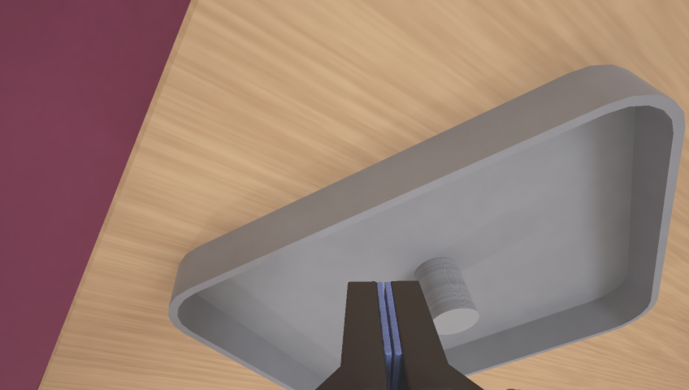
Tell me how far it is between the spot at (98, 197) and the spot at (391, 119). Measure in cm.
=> 132.9 cm
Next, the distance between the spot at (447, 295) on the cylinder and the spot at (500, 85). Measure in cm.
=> 10.6 cm
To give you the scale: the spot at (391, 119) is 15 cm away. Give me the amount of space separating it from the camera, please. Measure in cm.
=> 15 cm
